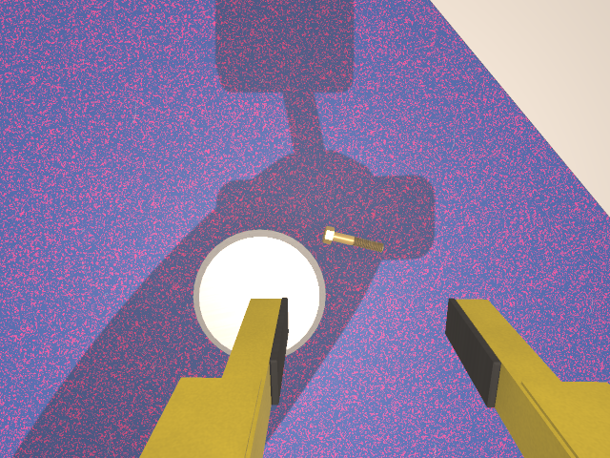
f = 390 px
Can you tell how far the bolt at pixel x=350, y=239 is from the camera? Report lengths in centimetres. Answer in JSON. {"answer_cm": 32.2}
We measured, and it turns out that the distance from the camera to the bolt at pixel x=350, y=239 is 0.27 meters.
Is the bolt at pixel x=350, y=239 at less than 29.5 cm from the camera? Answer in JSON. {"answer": true}
